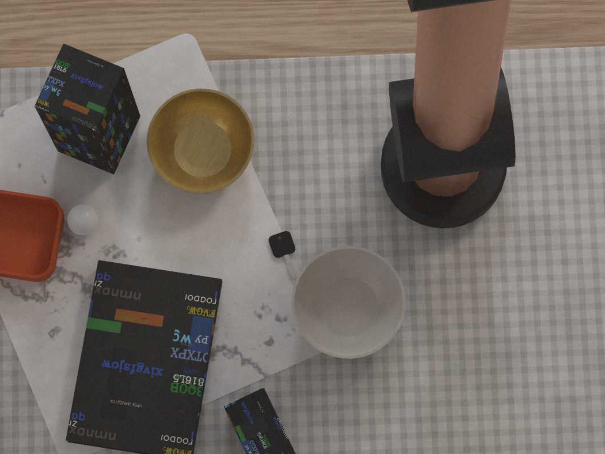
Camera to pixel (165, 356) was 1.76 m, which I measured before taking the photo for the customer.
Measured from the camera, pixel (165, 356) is 1.76 m away.
